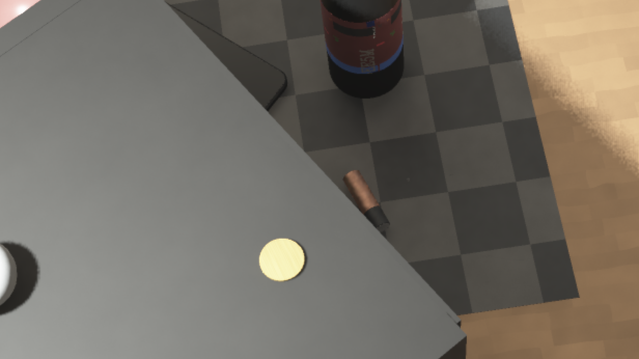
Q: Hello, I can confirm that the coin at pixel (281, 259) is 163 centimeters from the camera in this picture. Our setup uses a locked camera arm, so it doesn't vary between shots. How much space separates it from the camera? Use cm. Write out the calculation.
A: Distance: about 163.0 cm (as stated)
There's nothing to calculate: the depth is 163.0 cm.
